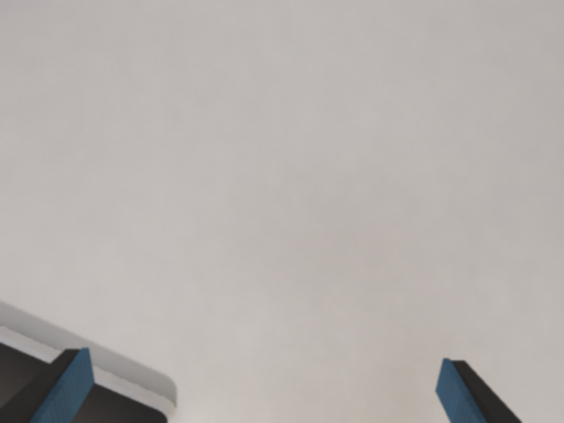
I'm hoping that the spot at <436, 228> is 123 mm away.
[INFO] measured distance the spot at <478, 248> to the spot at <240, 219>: 104 mm
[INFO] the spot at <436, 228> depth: 163 mm
